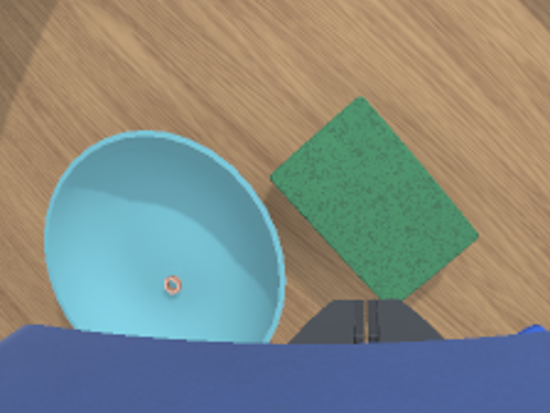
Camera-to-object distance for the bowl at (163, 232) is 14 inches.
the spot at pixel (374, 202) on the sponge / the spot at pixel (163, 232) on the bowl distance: 7 inches
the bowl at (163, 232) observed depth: 14 inches
